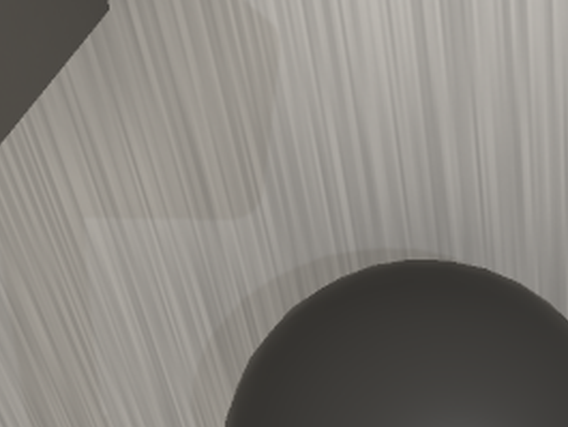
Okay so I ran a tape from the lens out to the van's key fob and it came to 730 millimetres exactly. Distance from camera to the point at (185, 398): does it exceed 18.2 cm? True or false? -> True.
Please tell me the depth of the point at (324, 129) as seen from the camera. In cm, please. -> 17.6
